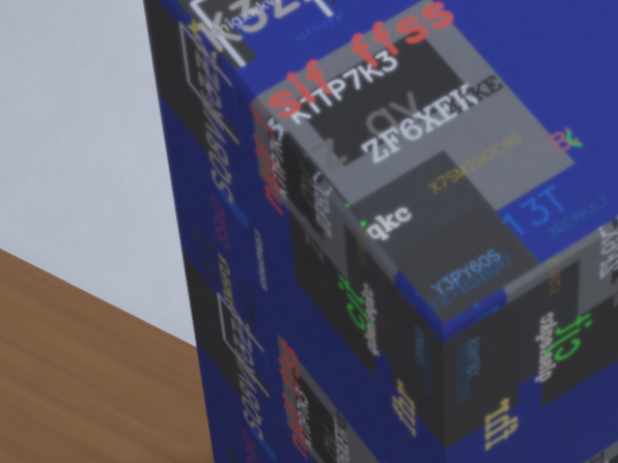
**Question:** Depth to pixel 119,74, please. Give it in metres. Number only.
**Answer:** 0.67

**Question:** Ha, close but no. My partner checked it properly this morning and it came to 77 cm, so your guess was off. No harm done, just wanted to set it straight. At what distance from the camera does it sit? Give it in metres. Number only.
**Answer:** 0.77

